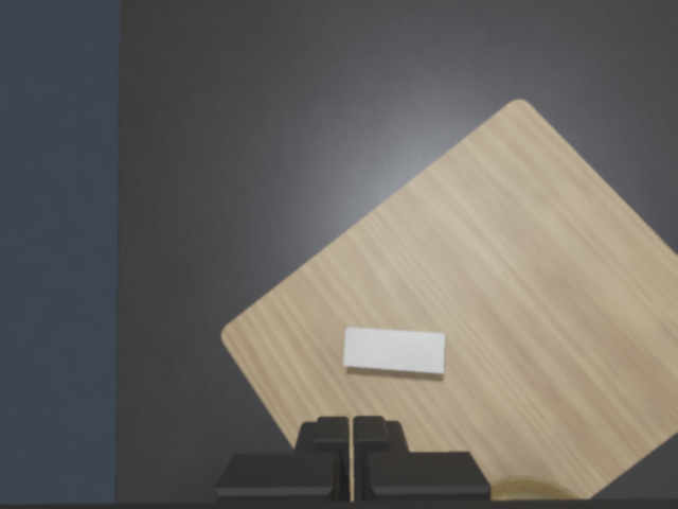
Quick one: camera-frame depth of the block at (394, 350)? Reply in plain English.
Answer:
The depth is 42.9 centimeters.
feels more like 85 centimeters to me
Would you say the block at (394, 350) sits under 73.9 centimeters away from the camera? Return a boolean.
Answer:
True
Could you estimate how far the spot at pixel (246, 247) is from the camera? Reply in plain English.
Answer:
It's roughly 49.2 centimeters from the lens.
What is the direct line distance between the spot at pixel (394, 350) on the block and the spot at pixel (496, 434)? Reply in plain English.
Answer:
About 10 centimeters, straight-line.
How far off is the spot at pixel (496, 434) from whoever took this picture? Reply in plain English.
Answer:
Approximately 42.6 centimeters.
